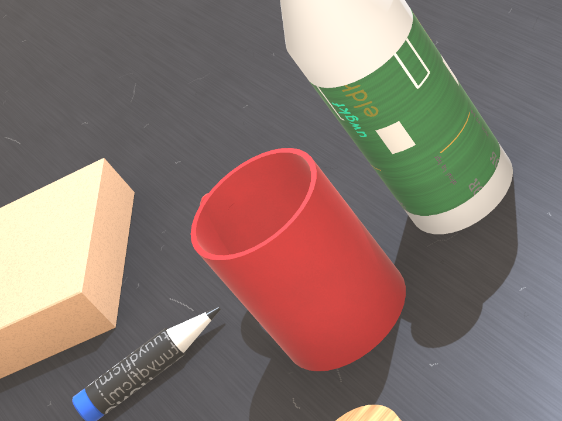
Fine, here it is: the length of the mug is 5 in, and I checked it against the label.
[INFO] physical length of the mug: 5 in
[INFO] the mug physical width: 3 in
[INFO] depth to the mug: 32 in
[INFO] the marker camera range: 37 in
